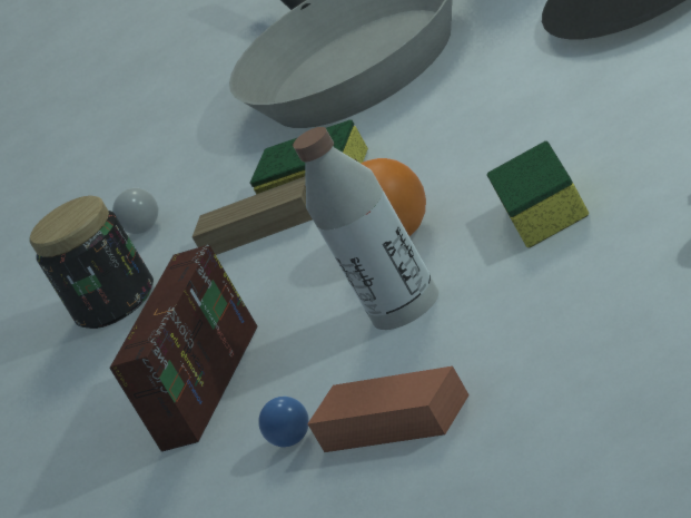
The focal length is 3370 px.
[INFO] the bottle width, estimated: 6 cm.
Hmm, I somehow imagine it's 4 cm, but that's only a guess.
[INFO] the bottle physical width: 6 cm.
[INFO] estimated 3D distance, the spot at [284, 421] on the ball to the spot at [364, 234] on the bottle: 17 cm.
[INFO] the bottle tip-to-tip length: 18 cm.
